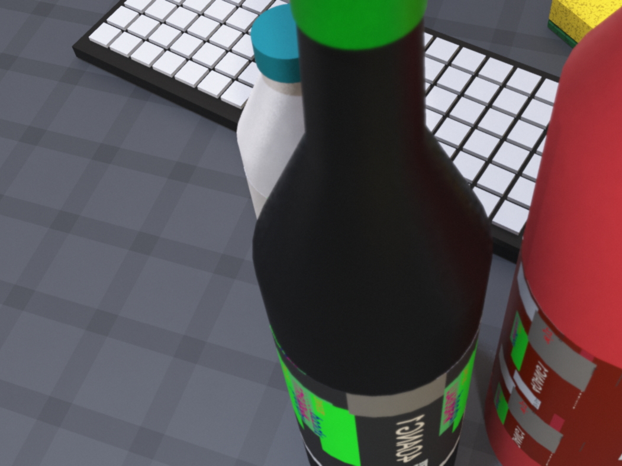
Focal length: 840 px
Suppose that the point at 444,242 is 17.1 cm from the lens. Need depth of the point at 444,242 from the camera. 17.1 cm.
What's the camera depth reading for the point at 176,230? 36.8 cm.
